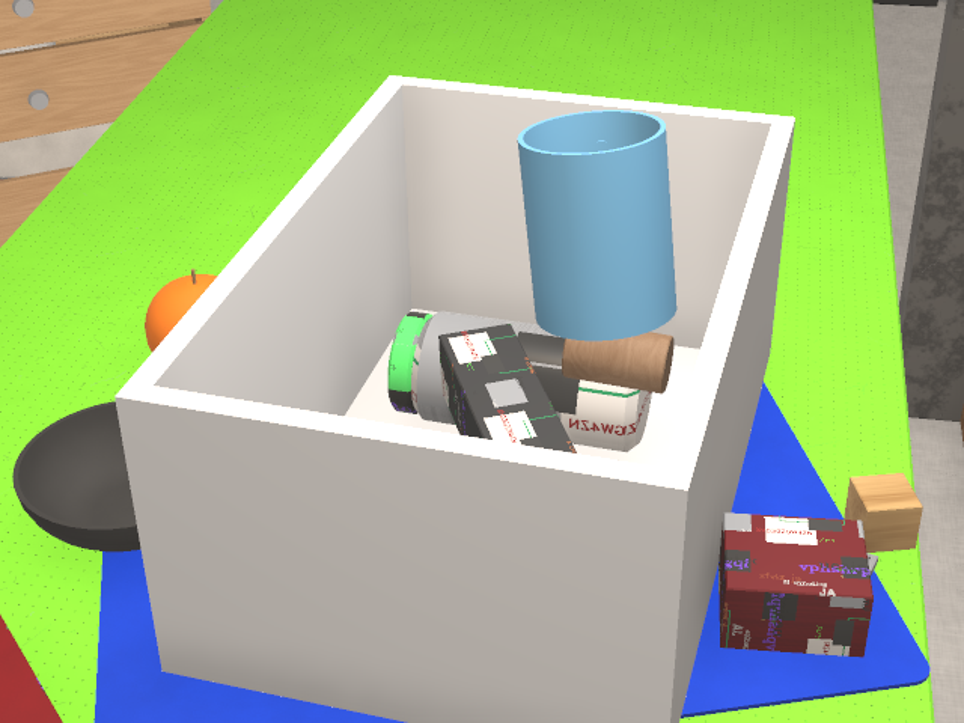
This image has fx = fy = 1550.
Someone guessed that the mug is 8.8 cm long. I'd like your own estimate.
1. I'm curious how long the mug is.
about 13.3 cm
